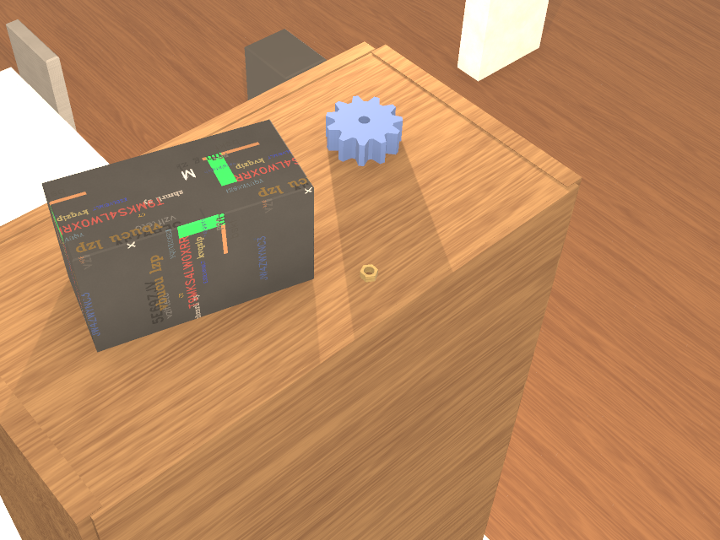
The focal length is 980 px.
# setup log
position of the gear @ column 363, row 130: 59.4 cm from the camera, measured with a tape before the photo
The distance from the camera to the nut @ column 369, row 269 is 53.8 cm.
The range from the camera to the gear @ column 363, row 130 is 59.4 cm.
